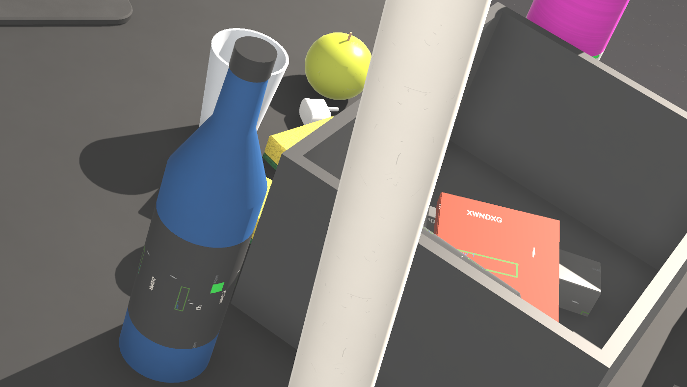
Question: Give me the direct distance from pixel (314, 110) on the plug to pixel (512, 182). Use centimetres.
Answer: 22.6

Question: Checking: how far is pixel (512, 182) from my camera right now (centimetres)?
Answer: 138.7

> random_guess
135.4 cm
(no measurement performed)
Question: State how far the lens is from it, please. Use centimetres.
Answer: 138.7

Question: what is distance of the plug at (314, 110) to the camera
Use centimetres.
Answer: 134.6

